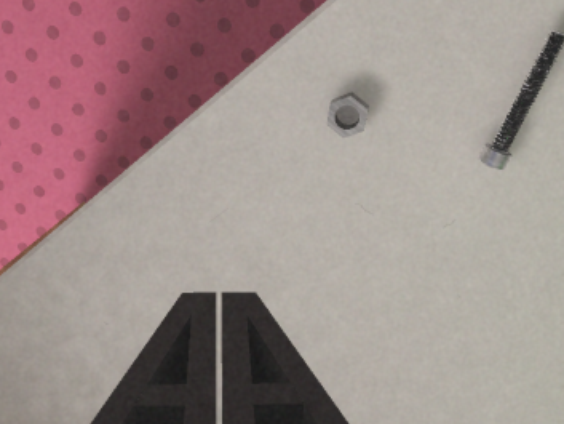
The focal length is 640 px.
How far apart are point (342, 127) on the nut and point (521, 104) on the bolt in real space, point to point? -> 5.7 centimeters.
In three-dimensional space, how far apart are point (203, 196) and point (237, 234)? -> 2 centimeters.
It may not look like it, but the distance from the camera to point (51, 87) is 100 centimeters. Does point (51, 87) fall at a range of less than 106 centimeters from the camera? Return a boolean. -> True
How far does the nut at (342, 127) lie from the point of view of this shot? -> 20.6 centimeters.
